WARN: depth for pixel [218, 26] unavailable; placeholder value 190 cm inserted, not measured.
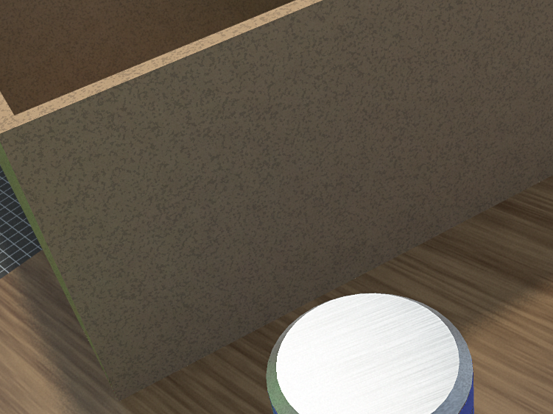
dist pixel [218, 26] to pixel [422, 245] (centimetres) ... 29
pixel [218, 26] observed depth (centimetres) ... 67
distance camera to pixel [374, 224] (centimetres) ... 45
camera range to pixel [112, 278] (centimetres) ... 38
